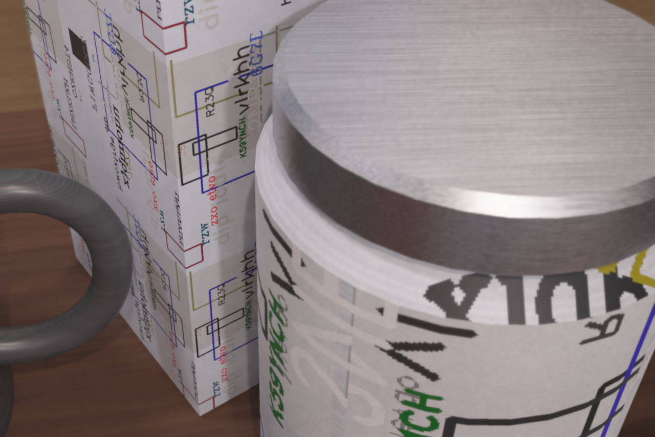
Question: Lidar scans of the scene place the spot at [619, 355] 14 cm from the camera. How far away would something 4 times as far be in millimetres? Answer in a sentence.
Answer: It works out to 560 mm.

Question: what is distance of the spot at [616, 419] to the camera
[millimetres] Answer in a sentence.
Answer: It's 160 mm away.

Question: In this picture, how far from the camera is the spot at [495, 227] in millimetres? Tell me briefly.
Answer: 119 mm.

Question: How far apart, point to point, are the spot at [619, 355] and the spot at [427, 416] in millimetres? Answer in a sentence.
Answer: I get 32 mm.

